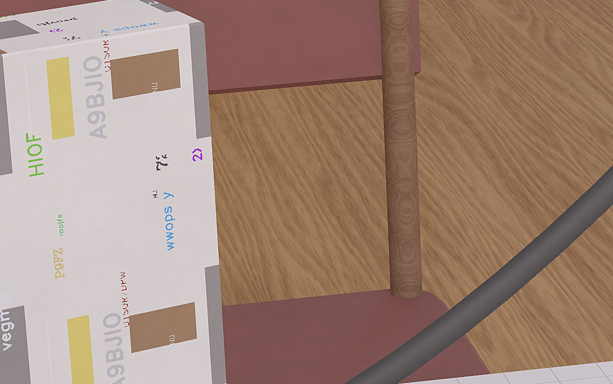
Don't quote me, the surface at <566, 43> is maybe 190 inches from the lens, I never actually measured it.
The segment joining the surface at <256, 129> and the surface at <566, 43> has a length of 30 inches.
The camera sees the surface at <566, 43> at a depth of 193 inches.
